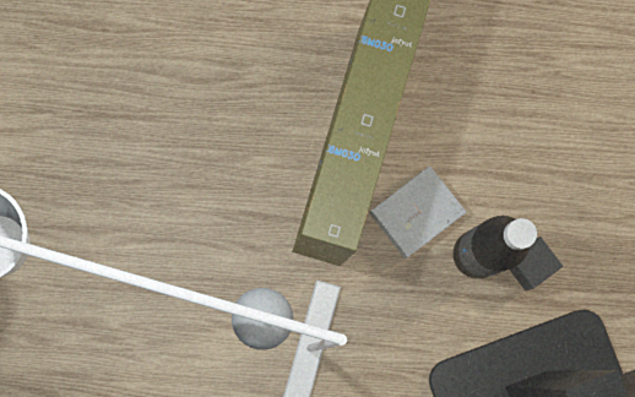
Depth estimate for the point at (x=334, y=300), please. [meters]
Around 1.5 metres
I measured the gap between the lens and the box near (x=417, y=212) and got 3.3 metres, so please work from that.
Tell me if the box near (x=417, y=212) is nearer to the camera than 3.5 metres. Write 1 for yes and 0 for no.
1
